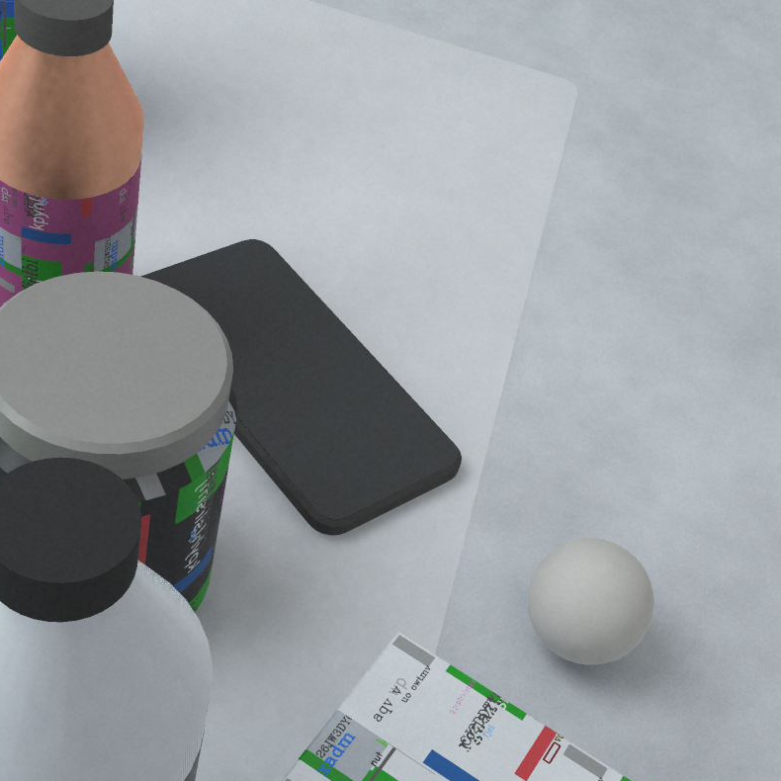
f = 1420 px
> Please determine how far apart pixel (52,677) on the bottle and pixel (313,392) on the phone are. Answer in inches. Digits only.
10.6
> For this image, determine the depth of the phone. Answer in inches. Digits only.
21.3
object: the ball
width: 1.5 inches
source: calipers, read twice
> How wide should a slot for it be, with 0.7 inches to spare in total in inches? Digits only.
2.2
